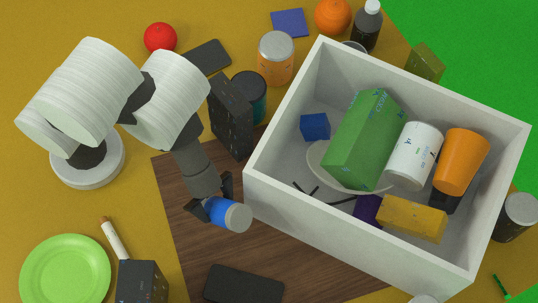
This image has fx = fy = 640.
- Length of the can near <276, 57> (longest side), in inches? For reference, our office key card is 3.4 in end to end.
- 4.8 in
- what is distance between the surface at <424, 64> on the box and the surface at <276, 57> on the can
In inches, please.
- 12 in
